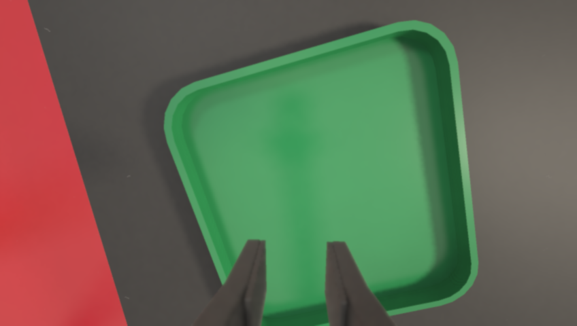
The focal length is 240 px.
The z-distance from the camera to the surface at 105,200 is 217 mm.
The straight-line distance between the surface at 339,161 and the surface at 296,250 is 93 mm.
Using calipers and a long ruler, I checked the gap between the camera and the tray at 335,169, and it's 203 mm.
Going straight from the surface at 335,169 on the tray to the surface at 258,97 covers 88 mm.
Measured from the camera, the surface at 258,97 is 190 mm away.
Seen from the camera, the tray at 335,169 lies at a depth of 203 mm.
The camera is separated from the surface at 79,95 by 195 mm.
